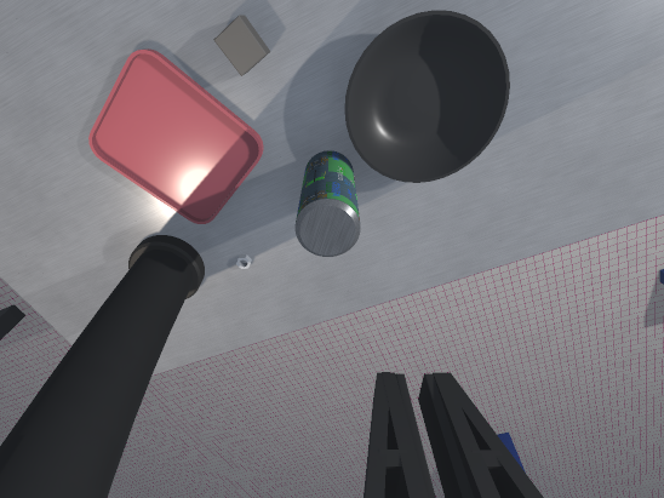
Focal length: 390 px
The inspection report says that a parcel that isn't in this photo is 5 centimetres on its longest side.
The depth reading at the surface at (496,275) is 148 centimetres.
